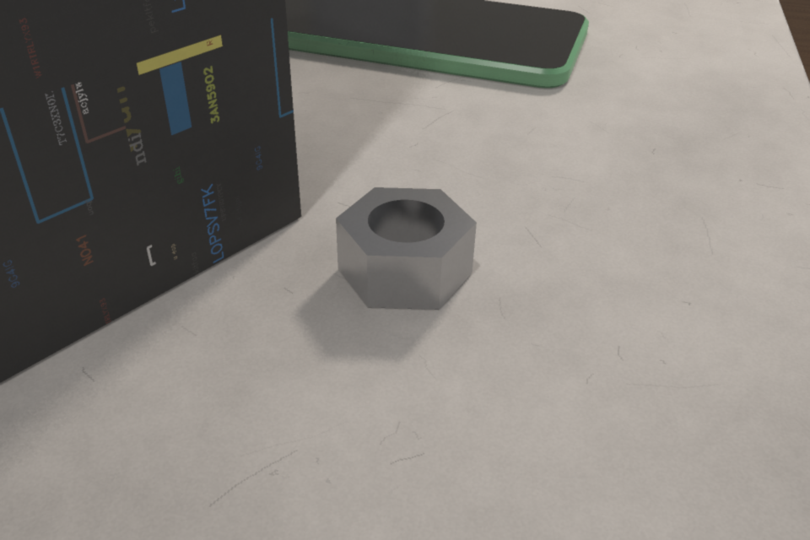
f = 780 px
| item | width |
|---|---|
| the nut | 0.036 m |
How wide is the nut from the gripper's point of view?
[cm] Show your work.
True size = 3.6 cm, as given
There's nothing to calculate: the width is 3.6 cm.
